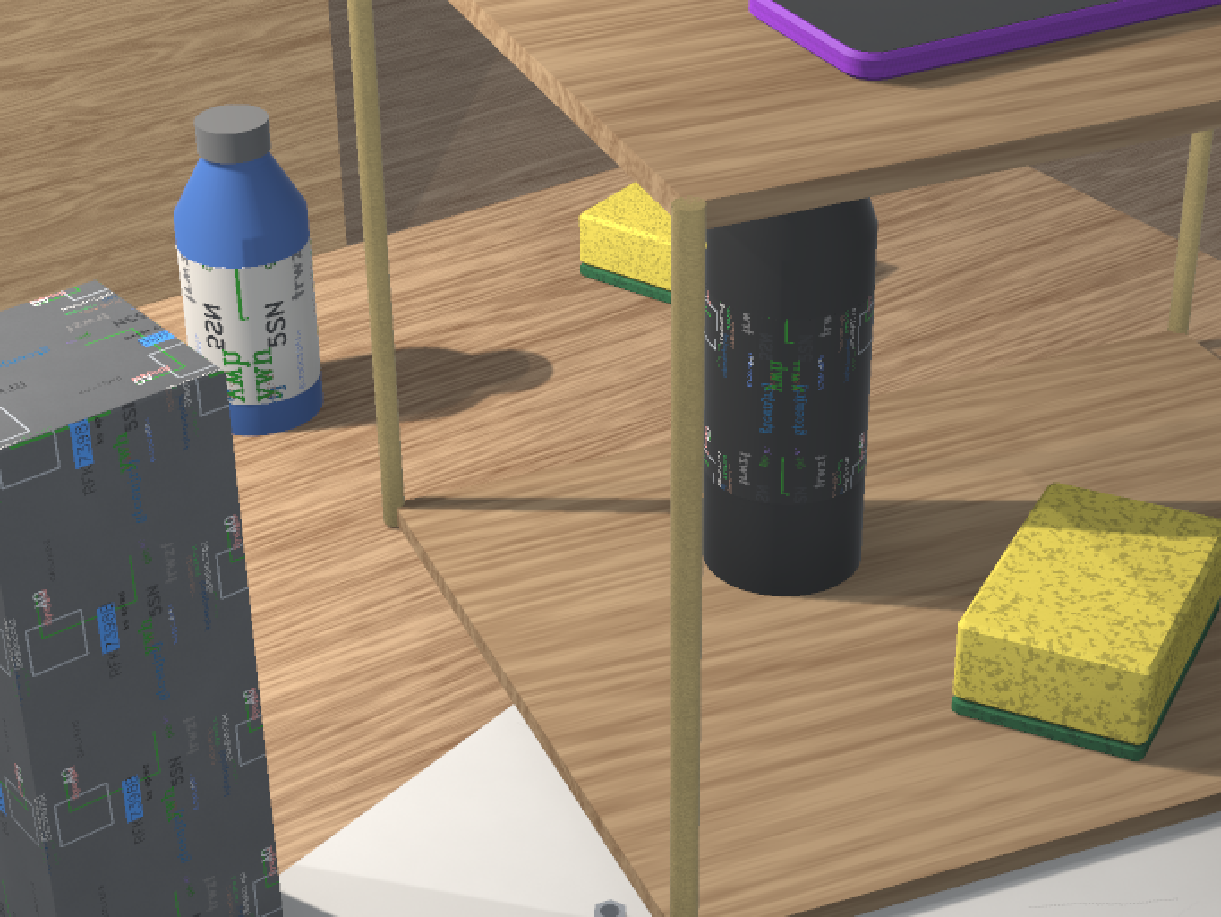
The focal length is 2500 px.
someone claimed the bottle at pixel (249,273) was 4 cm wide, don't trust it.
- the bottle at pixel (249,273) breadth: 5 cm
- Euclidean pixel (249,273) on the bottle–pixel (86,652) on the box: 36 cm
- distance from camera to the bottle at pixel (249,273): 102 cm
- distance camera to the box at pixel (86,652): 68 cm
